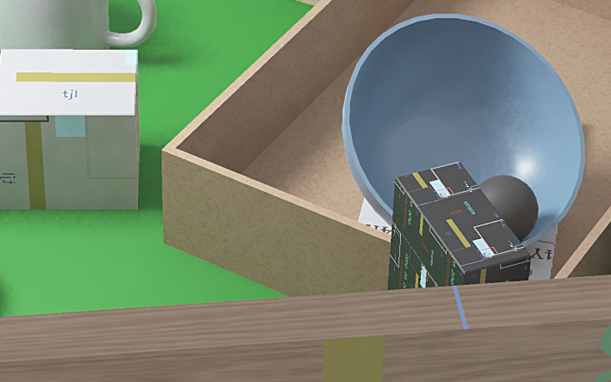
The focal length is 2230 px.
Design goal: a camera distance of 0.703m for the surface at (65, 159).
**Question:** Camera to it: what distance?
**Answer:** approx. 1.403m

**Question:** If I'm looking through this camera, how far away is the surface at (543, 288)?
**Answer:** approx. 0.696m

